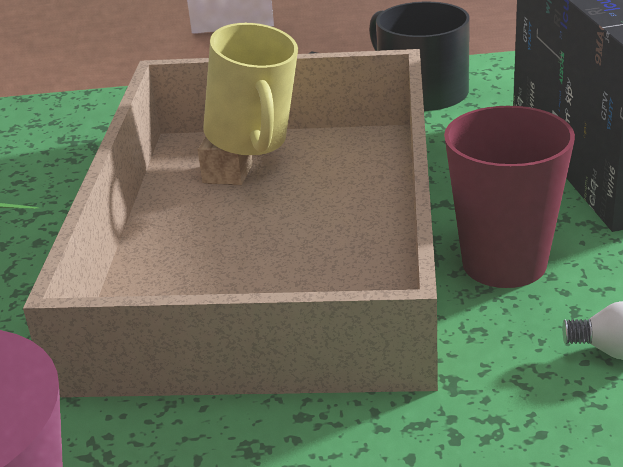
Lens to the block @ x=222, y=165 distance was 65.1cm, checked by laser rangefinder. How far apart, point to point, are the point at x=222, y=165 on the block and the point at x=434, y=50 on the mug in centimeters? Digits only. 16.9
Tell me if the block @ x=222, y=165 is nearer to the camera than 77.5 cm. Yes
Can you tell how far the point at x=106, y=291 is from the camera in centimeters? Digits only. 57.2
